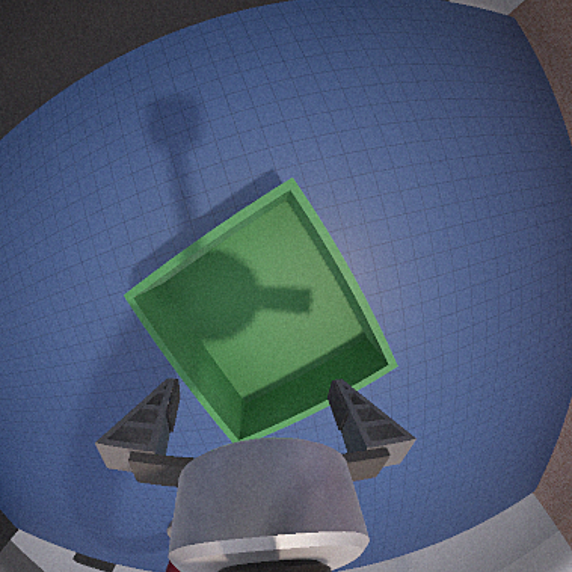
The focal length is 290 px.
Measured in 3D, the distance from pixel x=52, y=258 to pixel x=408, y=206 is 437 millimeters.
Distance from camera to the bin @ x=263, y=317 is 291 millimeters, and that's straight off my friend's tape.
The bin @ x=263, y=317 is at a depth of 291 millimeters.
